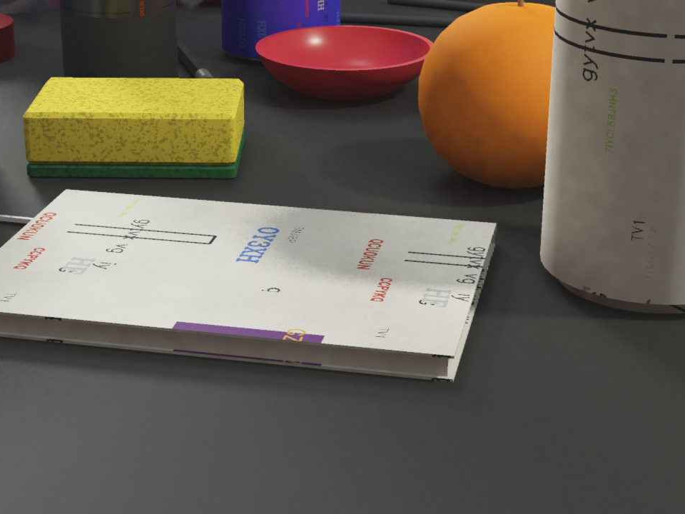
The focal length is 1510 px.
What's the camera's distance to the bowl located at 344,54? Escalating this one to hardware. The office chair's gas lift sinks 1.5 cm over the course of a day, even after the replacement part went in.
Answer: Its depth is about 80.9 cm.
